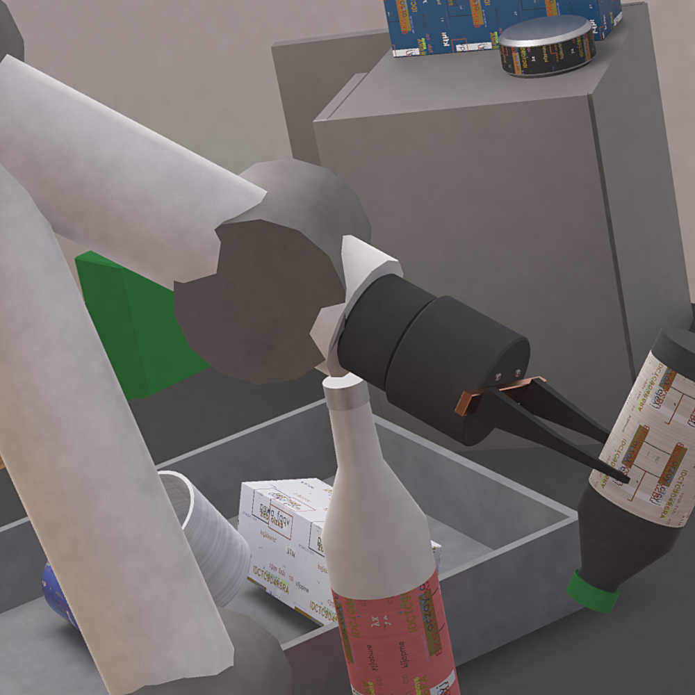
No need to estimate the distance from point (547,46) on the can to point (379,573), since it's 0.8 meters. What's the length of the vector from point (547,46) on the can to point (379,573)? 0.8 meters
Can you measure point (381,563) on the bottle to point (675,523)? ~0.37 meters
